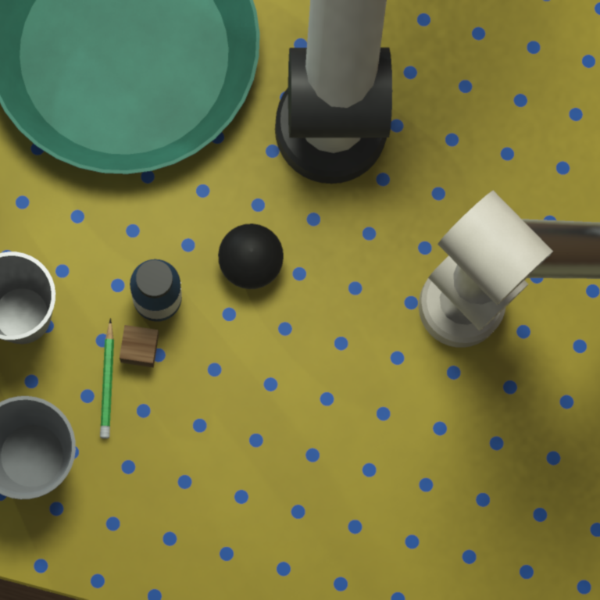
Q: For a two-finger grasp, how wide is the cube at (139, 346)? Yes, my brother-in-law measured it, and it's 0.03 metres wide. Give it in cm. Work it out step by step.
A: True size ~ 3.0 cm (given)
So the width is 3.0 cm.
